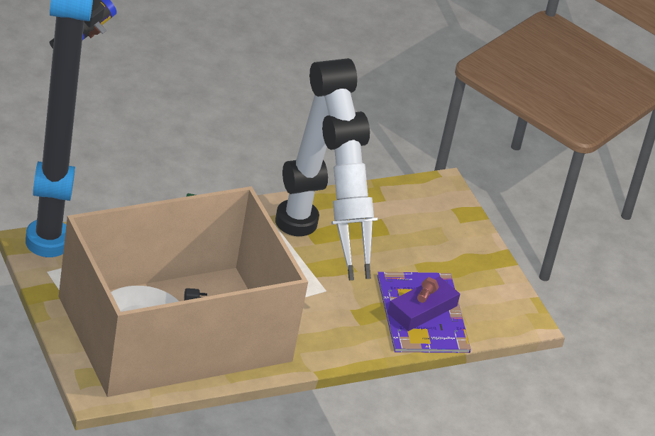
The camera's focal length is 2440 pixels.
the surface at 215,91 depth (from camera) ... 676 centimetres
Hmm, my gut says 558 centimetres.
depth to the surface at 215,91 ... 676 centimetres
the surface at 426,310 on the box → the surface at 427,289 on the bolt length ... 5 centimetres
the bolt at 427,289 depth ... 509 centimetres
